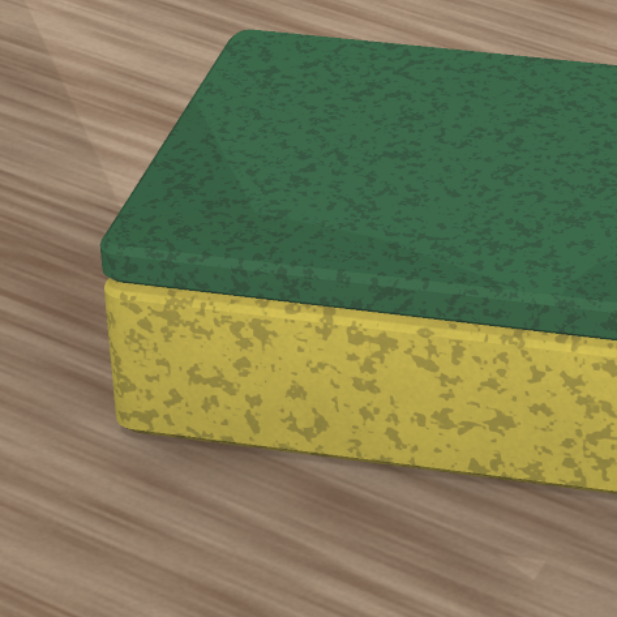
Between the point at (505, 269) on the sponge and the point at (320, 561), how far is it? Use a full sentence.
The straight-line distance between the point at (505, 269) on the sponge and the point at (320, 561) is 46 mm.
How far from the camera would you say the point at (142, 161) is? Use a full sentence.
The point at (142, 161) is at a depth of 511 mm.
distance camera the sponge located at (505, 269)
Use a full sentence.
The z-distance from the camera to the sponge located at (505, 269) is 420 mm.
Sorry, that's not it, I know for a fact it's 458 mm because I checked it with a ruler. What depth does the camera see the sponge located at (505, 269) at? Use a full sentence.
The scene depth at the sponge located at (505, 269) is 458 mm.
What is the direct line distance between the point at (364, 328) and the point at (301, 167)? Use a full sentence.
The straight-line distance between the point at (364, 328) and the point at (301, 167) is 34 mm.
